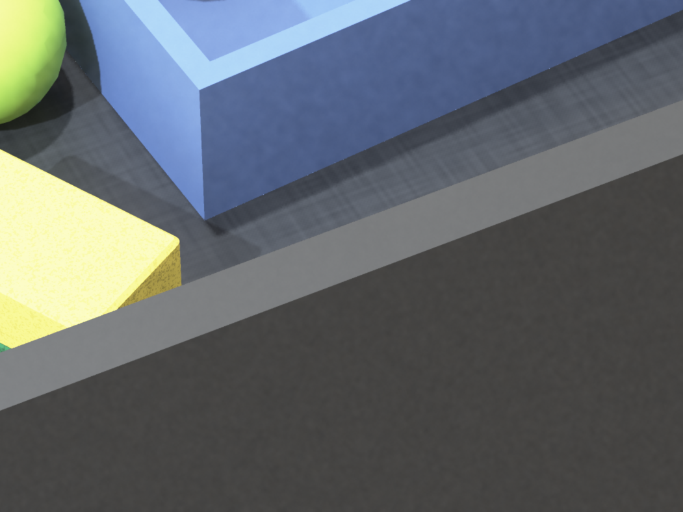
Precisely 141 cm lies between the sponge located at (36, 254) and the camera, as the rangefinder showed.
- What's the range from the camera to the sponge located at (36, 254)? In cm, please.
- 141 centimeters
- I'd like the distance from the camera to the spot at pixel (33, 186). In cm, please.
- 143.5 centimeters
